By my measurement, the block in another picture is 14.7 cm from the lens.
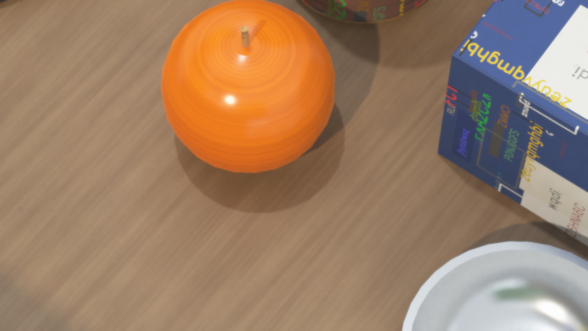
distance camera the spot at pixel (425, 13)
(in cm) 64 cm
